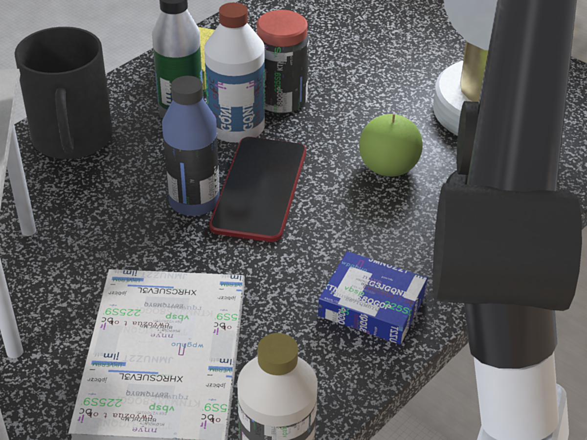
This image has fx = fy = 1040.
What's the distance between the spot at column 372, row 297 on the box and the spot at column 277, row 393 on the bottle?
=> 0.213 metres
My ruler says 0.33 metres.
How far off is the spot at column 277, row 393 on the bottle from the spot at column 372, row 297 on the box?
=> 0.33 metres
